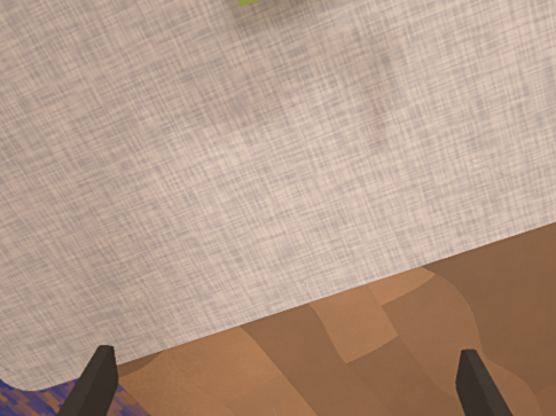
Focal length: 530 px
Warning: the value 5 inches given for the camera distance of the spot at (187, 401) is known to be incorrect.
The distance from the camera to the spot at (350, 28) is 7 inches.
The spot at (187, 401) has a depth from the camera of 10 inches.
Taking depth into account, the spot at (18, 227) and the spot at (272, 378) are 5 inches apart.
